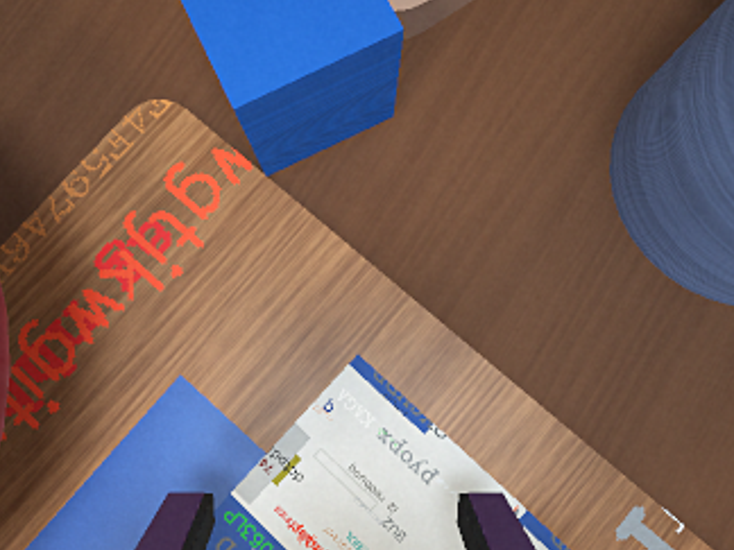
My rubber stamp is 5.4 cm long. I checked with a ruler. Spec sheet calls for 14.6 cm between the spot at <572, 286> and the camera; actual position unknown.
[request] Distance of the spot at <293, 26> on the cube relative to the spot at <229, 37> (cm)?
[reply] Around 1.6 cm.
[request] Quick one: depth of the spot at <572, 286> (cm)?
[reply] Around 17.3 cm.
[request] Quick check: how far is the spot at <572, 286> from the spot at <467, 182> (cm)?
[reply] Around 4.6 cm.
